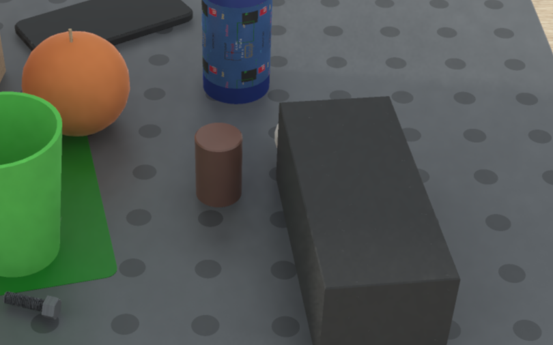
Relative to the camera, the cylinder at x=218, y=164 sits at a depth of 69 centimetres.
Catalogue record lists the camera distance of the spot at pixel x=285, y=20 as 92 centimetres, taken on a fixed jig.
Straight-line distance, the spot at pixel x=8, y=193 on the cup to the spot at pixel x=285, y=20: 39 centimetres.
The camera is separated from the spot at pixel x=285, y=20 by 92 centimetres.
